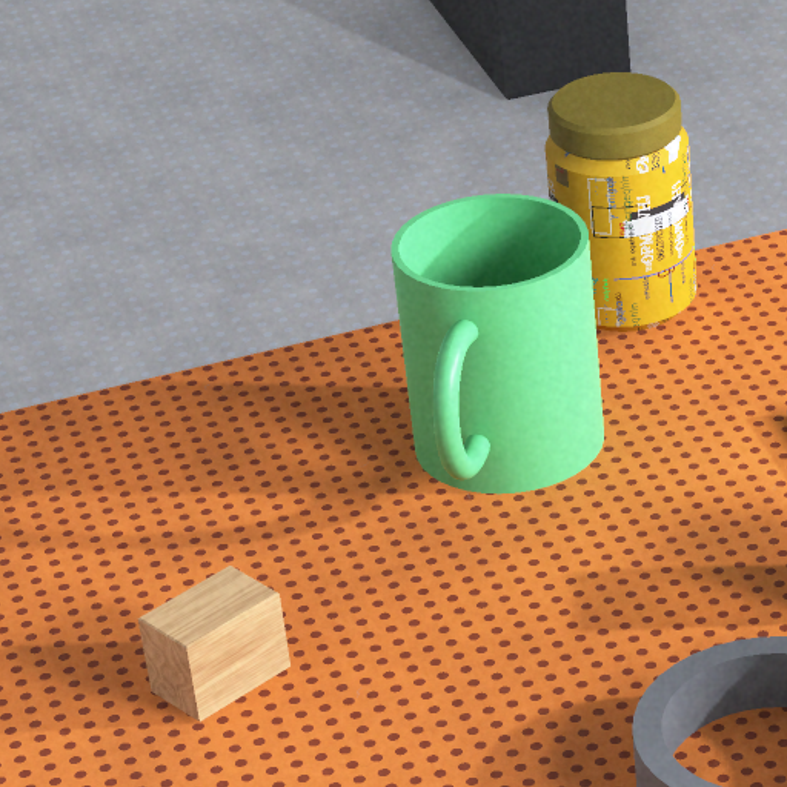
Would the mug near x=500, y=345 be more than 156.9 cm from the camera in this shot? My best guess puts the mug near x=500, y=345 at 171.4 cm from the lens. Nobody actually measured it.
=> Nope.
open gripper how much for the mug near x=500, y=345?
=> 7.5 cm.
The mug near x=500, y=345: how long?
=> 12 cm.
